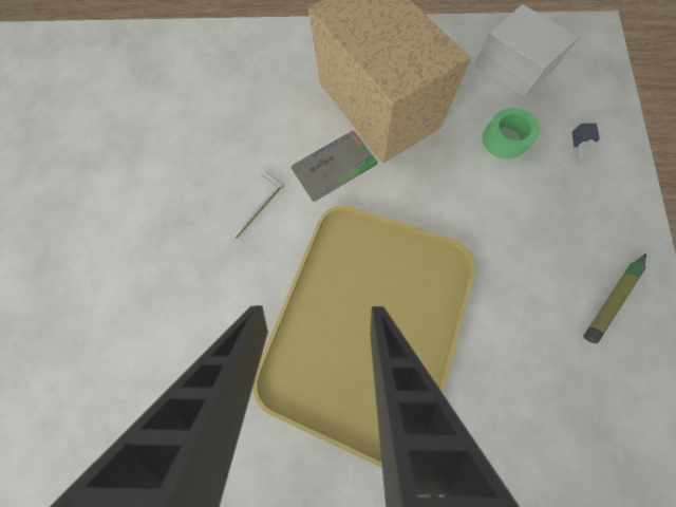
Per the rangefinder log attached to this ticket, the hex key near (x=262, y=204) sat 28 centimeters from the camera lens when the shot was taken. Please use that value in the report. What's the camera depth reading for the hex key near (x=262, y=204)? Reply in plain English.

28 centimeters, going by the figure you gave.

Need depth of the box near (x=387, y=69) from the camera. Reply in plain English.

21.7 centimeters.

